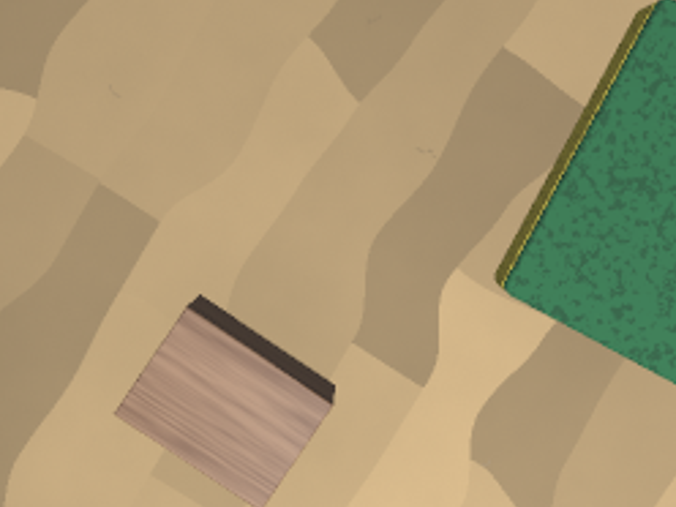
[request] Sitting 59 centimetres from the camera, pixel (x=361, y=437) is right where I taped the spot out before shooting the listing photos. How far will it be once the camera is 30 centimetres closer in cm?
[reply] That would be 29 centimetres.
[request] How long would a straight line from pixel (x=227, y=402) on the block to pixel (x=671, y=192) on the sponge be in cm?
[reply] Straight line: 20.3 centimetres.
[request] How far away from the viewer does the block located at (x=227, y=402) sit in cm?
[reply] That's 54.1 centimetres.
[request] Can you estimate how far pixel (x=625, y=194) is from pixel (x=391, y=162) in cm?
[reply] I get 10.7 centimetres.
